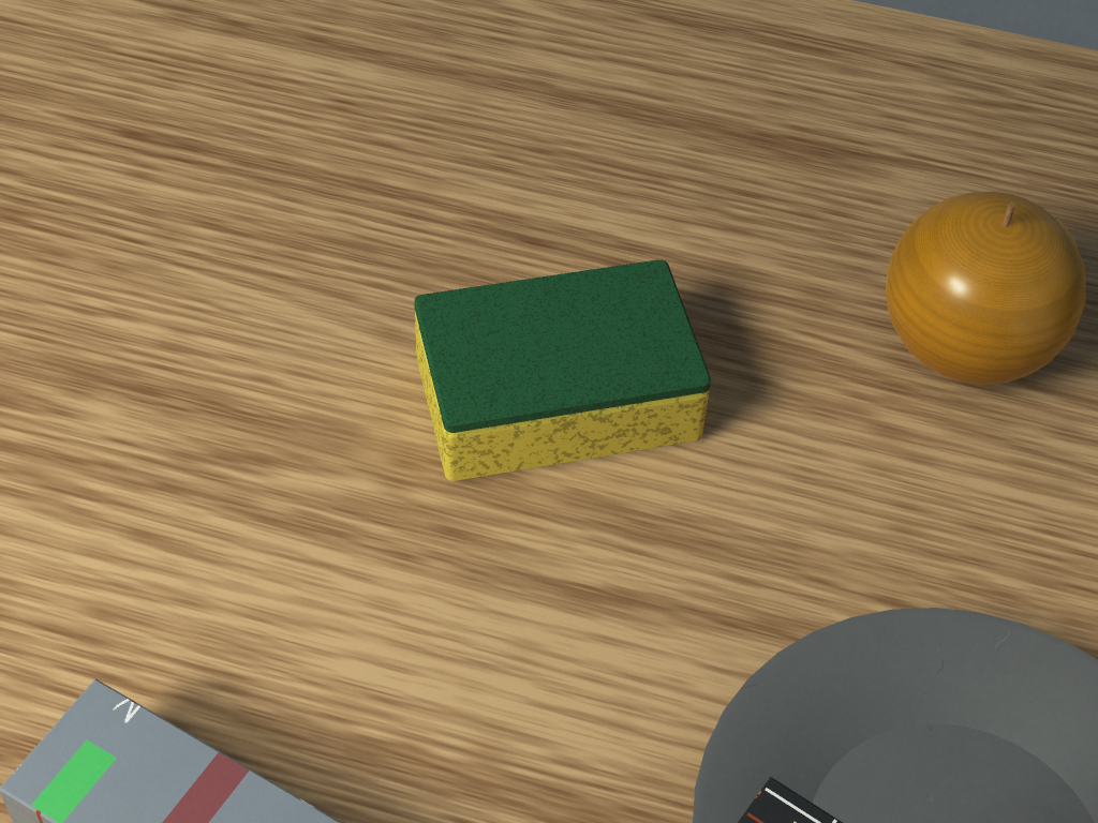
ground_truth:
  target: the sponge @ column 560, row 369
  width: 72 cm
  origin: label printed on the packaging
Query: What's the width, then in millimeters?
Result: Roughly 72 millimeters. The 72 cm figure must have the wrong number or unit.
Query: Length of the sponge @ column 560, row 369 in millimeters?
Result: Approx. 102 millimeters.
